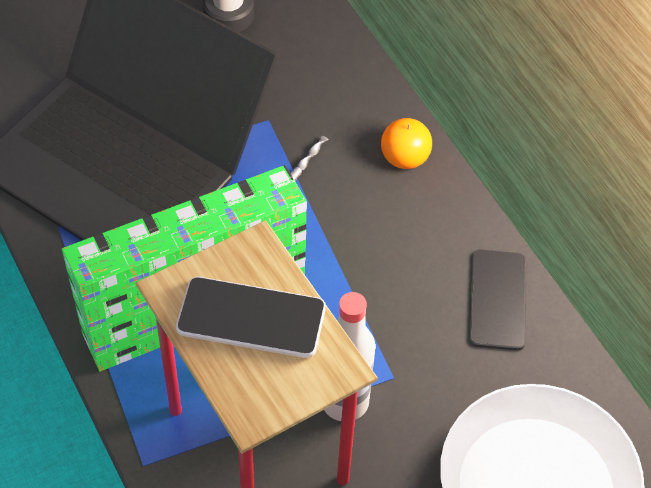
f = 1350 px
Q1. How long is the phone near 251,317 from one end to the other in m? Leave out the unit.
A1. 0.15

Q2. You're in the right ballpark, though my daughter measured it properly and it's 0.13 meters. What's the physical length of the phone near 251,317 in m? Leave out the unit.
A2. 0.13

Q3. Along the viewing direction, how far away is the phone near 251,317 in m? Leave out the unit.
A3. 1.24

